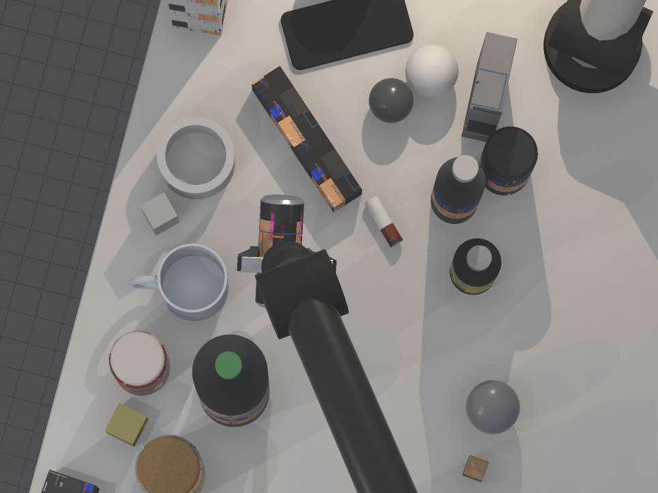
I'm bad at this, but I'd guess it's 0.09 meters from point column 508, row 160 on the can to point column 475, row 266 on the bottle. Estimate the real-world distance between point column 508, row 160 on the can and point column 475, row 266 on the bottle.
about 0.14 meters
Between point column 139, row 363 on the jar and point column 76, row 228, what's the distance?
about 0.98 meters
